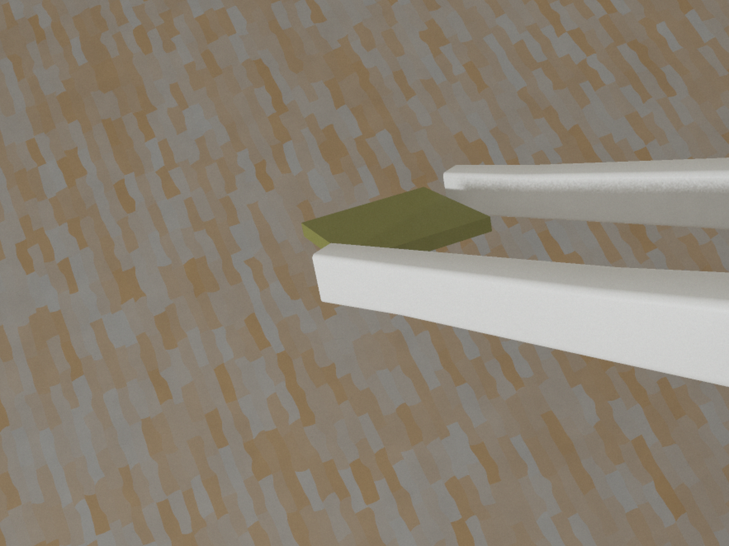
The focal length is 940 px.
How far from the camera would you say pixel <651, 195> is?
28 cm.

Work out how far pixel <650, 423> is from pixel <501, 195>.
106 cm.

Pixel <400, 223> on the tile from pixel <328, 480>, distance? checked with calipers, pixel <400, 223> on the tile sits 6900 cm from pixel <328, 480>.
6900 cm can't be right. It looks like about 107 cm.

